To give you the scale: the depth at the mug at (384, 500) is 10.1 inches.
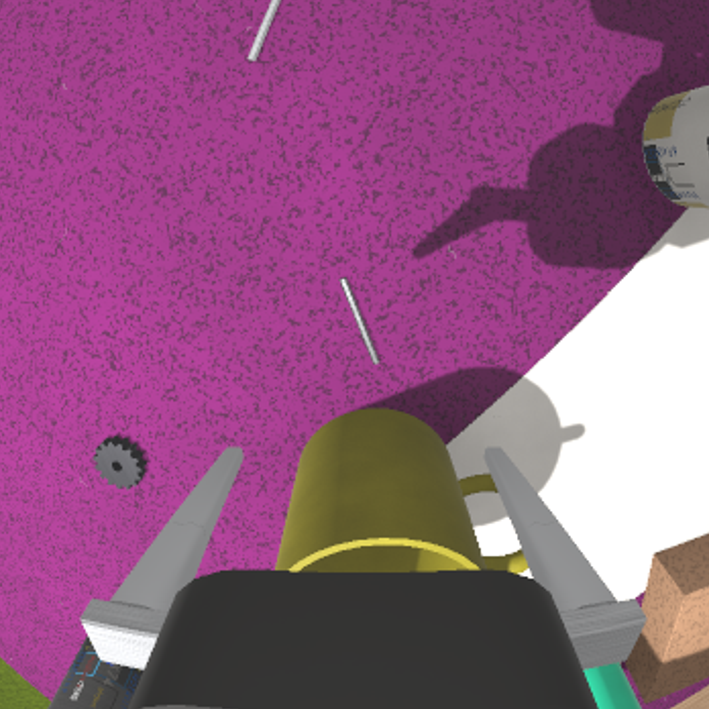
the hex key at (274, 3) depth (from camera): 11.1 inches
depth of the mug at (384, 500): 10.1 inches
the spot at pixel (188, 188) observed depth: 12.9 inches
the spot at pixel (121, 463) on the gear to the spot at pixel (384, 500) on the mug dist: 9.8 inches
